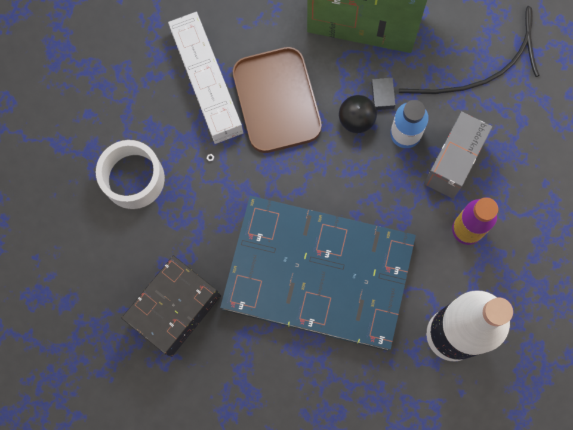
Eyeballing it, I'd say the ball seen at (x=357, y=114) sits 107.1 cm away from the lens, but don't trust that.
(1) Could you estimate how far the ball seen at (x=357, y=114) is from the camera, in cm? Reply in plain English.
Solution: The camera depth at the ball seen at (x=357, y=114) is 125.7 centimeters.
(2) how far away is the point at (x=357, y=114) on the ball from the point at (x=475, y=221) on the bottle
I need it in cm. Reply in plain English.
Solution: As the crow flies, the point at (x=475, y=221) on the bottle to the point at (x=357, y=114) on the ball is 23.7 centimeters.
